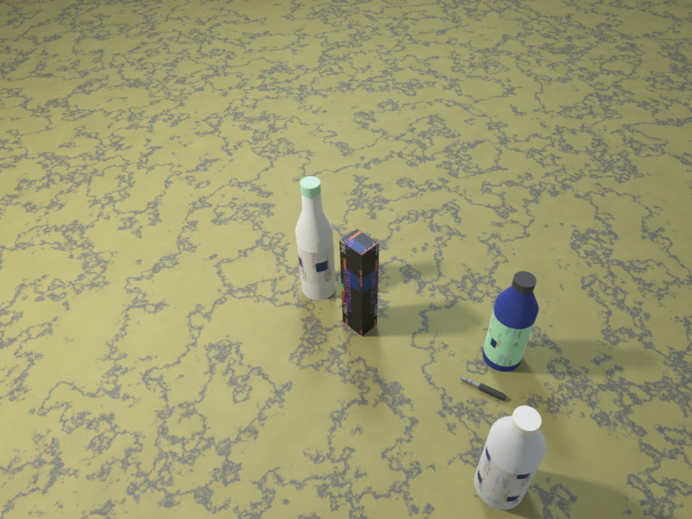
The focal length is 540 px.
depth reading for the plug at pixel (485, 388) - 805 millimetres
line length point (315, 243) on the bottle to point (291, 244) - 205 millimetres
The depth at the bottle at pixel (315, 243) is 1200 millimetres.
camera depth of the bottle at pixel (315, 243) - 1200 millimetres
